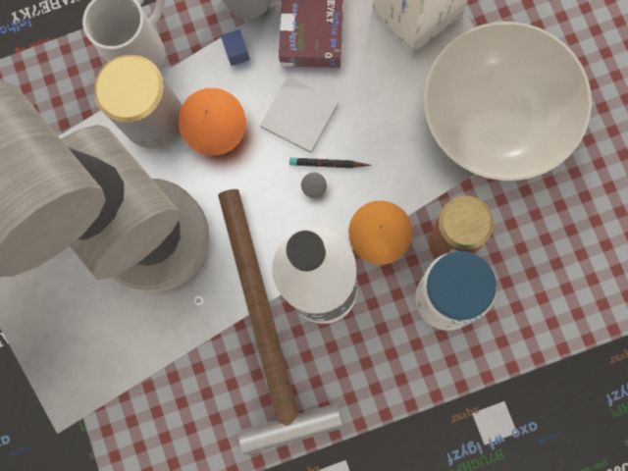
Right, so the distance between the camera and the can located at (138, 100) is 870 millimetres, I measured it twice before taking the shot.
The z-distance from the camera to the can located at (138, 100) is 870 millimetres.
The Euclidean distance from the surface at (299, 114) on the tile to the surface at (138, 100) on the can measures 190 millimetres.
